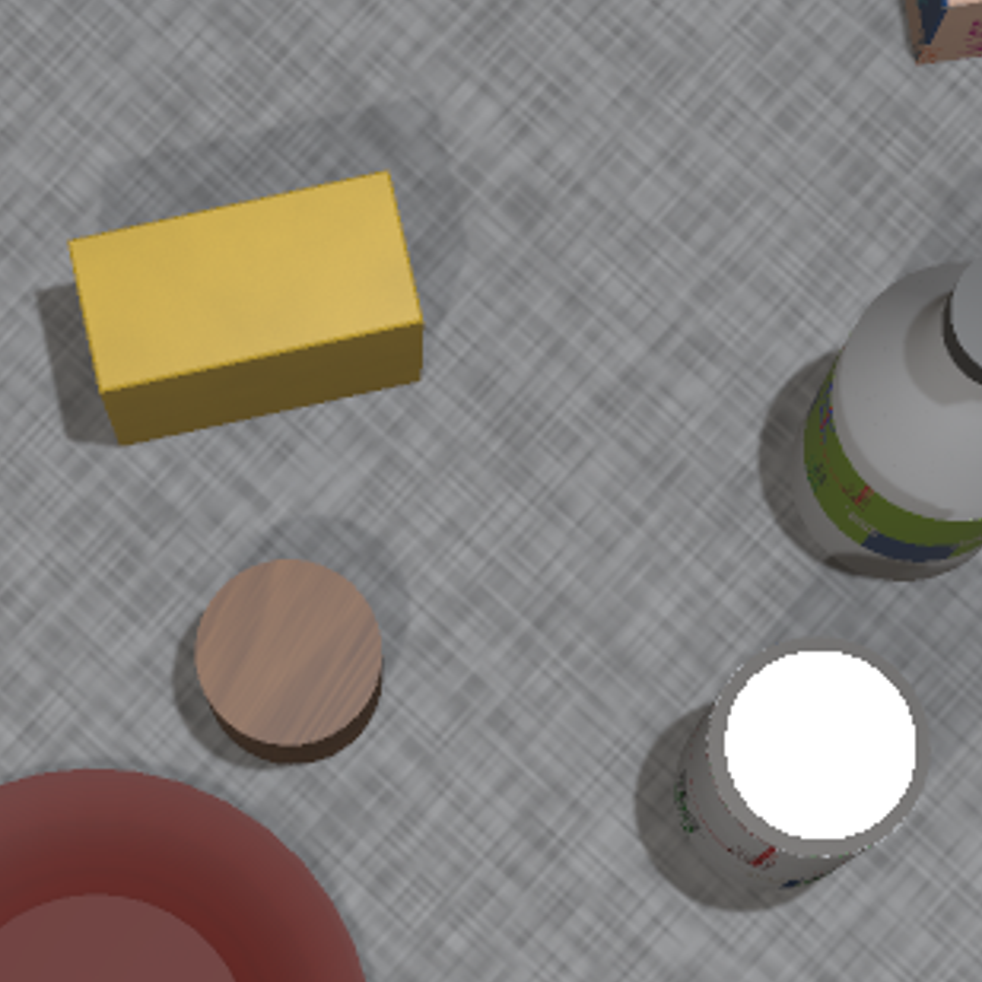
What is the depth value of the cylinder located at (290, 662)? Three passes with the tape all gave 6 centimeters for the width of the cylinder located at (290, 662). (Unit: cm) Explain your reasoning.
Actual size = 6.0 cm (given)
Edges: (198, 662), (379, 662)
Size in pixels = 379 - 198 = 181 px
Focal length: about 4480 px
Depth = focal length * actual size / size in pixels = 4480 * 6.0 / 181 = 148.5 cm
